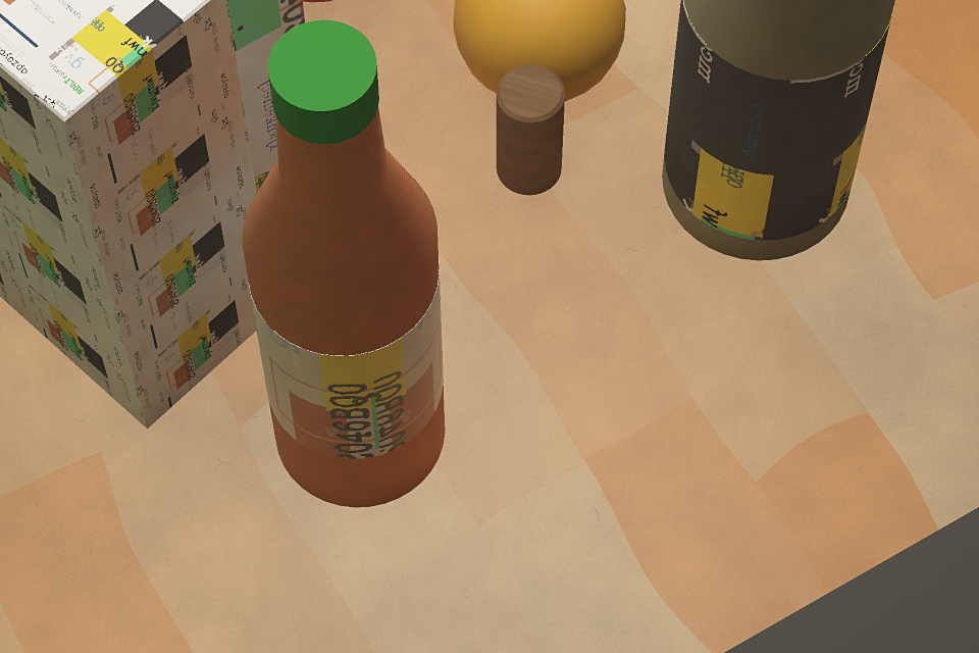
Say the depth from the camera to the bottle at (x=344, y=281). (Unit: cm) 77.5 cm
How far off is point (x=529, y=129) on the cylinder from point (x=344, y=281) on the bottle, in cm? 17 cm
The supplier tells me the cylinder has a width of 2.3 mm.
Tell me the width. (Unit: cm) About 2.3 cm, going by the photo. Is 2.3 mm a typo?
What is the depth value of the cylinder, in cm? 92.4 cm
